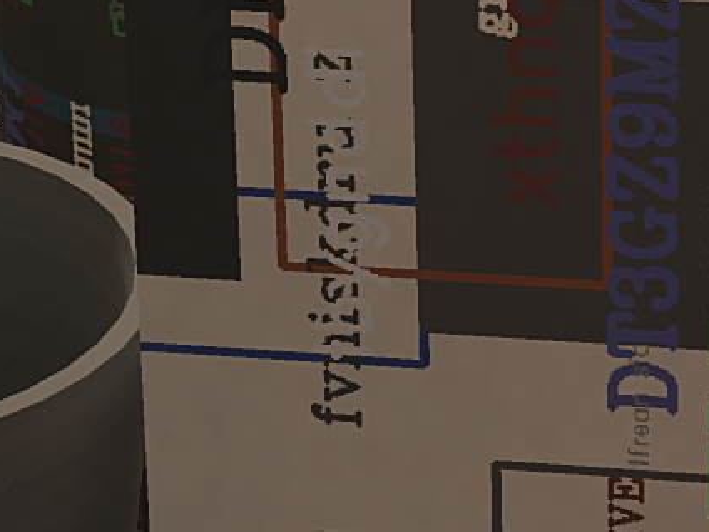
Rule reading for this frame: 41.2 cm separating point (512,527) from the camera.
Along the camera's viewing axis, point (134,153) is 40.2 cm out.
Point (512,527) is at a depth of 41.2 cm.
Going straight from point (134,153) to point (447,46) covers 2.6 cm.
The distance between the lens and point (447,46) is 39.4 cm.
